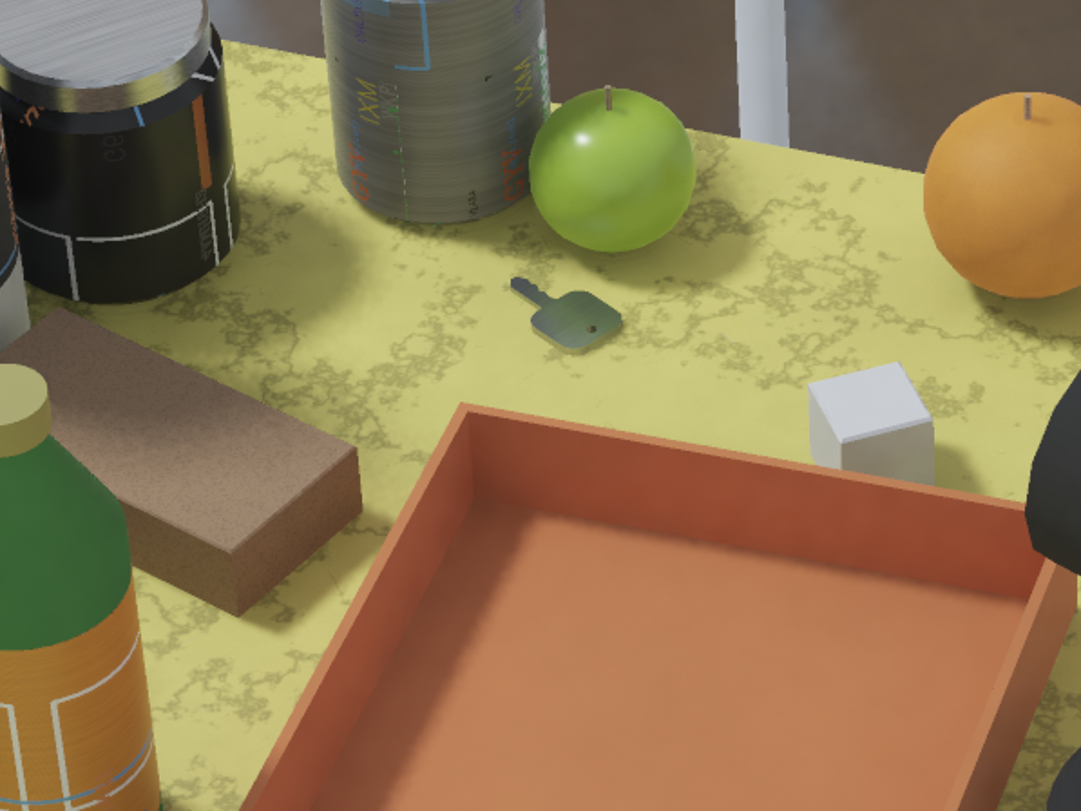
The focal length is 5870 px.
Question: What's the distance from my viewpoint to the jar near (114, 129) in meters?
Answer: 2.1 meters

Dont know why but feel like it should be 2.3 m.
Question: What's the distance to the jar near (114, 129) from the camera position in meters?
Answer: 2.1 meters

